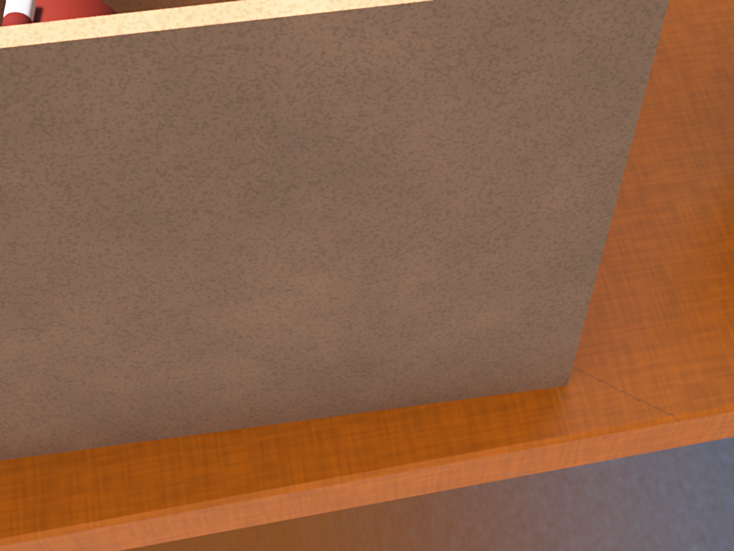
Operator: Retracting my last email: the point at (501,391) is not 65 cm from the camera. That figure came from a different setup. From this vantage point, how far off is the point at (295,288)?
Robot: 41 cm
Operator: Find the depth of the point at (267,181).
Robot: 36 cm
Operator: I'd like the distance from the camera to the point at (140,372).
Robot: 44 cm
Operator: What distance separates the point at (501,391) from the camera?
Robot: 49 cm
